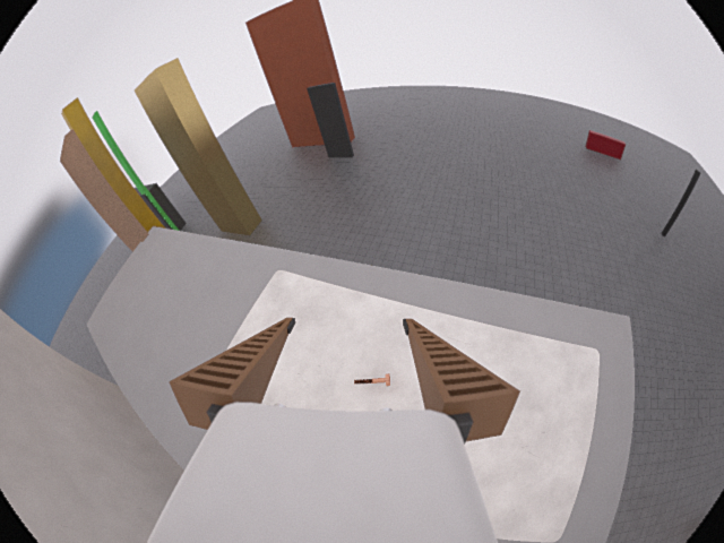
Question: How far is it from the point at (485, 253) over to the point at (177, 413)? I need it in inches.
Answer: 57in.

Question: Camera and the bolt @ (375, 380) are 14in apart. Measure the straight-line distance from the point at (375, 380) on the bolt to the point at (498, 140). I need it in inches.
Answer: 94in.

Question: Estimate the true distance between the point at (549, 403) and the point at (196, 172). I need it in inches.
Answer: 74in.

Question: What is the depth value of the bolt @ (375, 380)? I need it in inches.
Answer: 14in.

